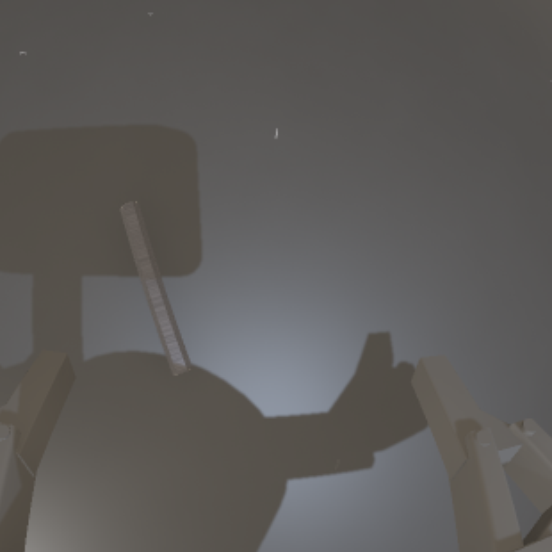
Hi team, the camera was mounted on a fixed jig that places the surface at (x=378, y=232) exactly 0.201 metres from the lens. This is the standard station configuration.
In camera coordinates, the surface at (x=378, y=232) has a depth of 0.201 metres.
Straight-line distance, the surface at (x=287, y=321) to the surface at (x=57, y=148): 0.147 metres.
